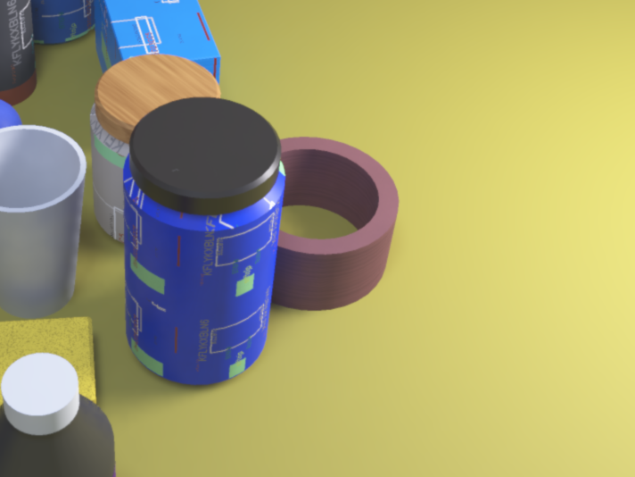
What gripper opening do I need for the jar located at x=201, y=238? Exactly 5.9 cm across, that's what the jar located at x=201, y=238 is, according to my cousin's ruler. 5.9 cm
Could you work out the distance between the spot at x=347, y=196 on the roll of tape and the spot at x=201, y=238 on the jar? 15.1 cm
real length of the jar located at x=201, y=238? 12.1 cm
